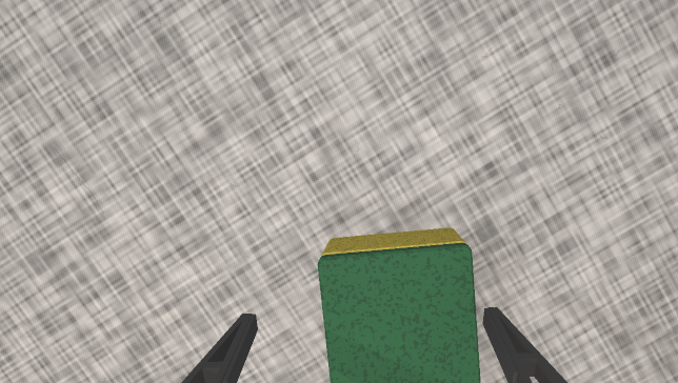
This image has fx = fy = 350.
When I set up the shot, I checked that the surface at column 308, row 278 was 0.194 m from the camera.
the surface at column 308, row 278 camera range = 0.194 m
